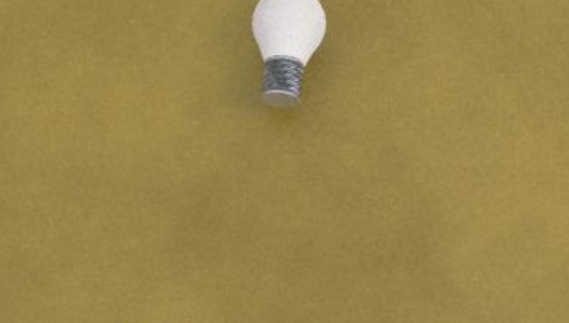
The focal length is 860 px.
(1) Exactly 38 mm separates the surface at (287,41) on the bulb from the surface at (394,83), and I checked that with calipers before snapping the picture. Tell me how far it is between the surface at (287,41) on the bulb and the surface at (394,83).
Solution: The straight-line distance between the surface at (287,41) on the bulb and the surface at (394,83) is 38 mm.
